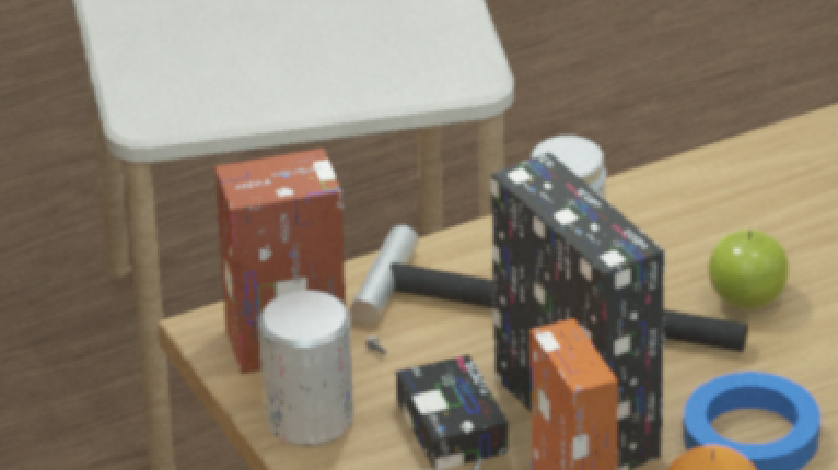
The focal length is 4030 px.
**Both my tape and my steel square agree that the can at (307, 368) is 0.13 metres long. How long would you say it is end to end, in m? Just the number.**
0.13

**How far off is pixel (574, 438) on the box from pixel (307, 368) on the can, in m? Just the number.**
0.27

